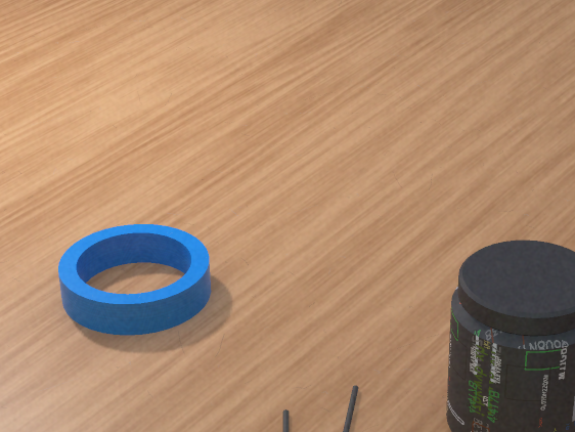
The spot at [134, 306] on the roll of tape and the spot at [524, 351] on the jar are 27 centimetres apart.
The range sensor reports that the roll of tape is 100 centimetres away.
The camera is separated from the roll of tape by 100 centimetres.
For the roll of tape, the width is 10 centimetres.
